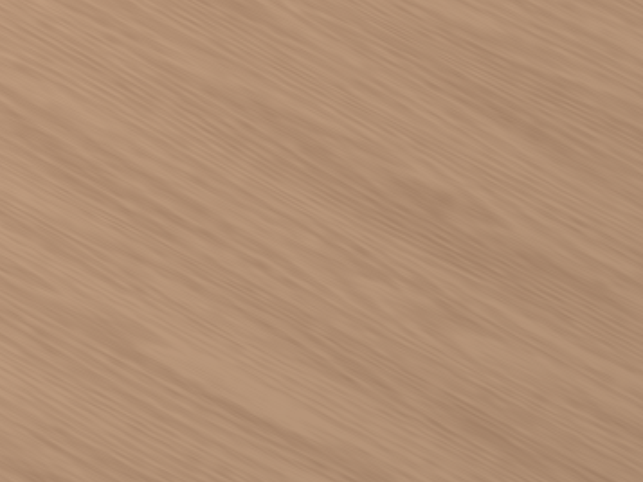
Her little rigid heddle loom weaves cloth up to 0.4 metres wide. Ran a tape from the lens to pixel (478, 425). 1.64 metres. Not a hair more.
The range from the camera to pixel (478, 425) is 1.64 metres.
